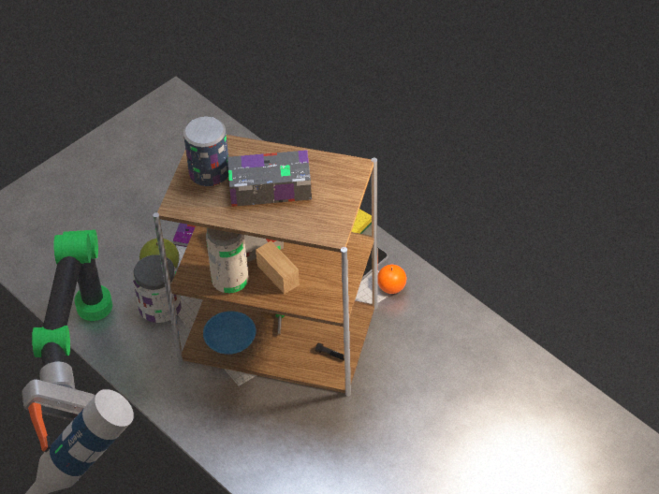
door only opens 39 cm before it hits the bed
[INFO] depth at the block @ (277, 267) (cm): 285
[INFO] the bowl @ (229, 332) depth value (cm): 307
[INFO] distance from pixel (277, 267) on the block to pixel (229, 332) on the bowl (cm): 28
